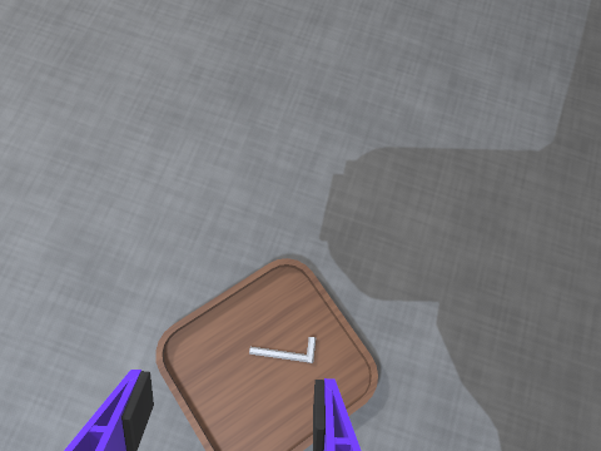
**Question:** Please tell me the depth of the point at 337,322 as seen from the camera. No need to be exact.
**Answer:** approx. 36 cm

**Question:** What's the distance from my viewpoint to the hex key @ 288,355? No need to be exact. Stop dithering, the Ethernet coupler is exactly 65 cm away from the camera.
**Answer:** approx. 34 cm

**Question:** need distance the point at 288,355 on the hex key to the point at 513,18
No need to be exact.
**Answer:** approx. 35 cm

